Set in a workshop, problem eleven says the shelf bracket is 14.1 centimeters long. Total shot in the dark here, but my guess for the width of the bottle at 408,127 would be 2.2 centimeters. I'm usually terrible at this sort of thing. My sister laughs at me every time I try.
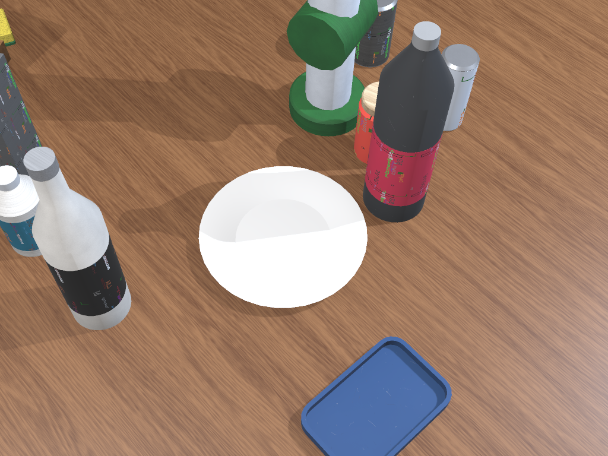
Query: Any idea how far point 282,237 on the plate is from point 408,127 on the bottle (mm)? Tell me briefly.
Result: Looks like 248 mm.
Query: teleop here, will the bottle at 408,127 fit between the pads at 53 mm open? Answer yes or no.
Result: no
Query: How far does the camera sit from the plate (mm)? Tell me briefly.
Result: That's 1048 mm.
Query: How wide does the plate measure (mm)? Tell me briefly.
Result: Around 227 mm across.
